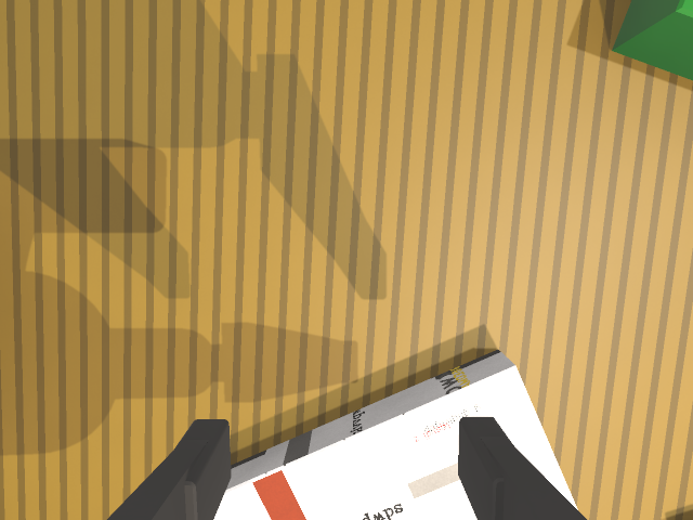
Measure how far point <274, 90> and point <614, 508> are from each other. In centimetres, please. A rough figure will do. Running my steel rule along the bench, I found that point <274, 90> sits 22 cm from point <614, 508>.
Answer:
22
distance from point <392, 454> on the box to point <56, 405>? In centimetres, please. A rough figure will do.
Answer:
14
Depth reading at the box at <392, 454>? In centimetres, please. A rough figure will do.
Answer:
16
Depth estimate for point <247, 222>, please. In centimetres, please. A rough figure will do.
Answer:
17
